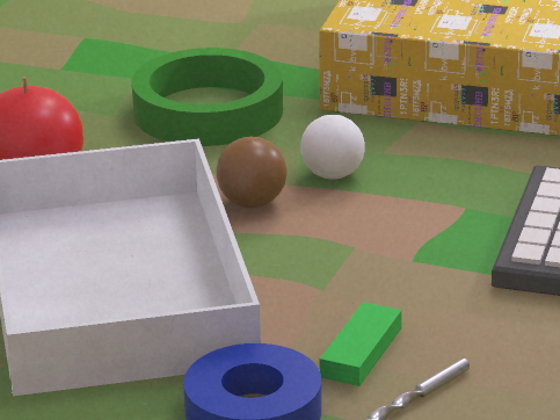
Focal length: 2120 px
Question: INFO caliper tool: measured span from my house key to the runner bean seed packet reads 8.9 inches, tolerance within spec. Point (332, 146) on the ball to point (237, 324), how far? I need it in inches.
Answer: 8.1

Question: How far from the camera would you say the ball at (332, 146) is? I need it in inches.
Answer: 50.8

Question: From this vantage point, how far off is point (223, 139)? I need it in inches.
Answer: 53.5

